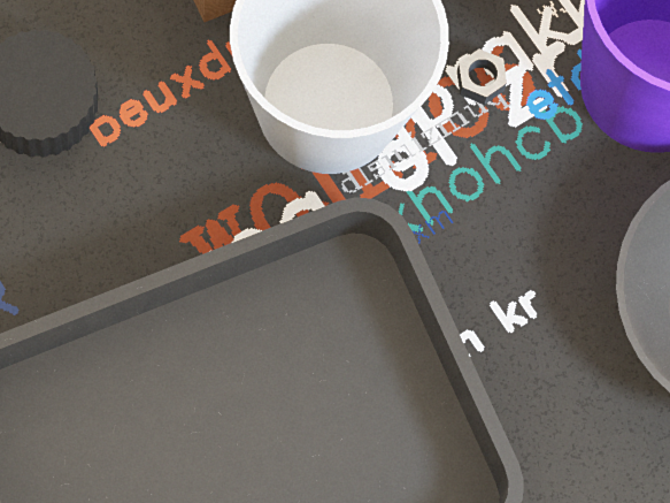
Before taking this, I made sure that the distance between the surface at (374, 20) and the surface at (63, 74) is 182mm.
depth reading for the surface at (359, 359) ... 1442mm.
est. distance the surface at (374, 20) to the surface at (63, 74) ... 182mm.
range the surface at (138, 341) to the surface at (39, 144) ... 127mm.
